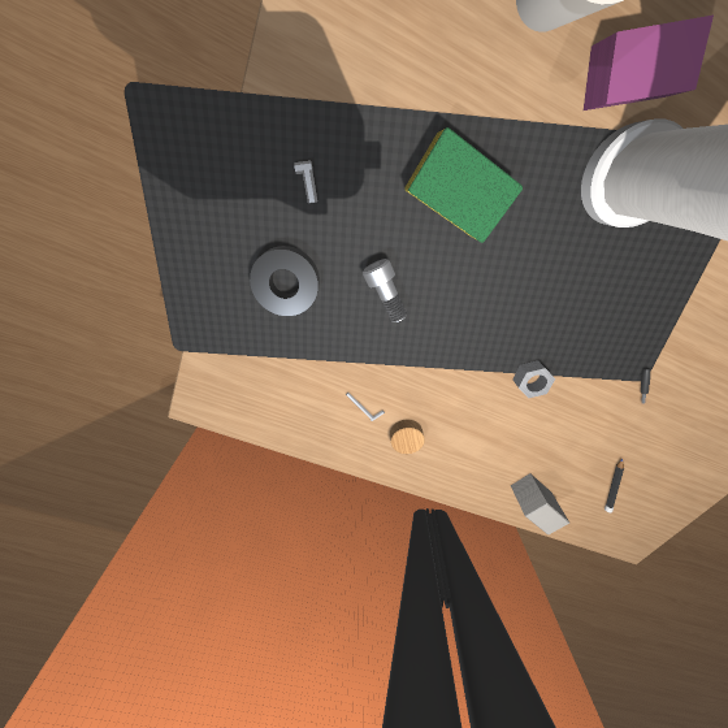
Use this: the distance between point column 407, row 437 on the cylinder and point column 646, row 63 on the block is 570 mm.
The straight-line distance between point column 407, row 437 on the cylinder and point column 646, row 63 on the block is 570 mm.
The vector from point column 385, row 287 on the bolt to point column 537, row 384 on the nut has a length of 322 mm.
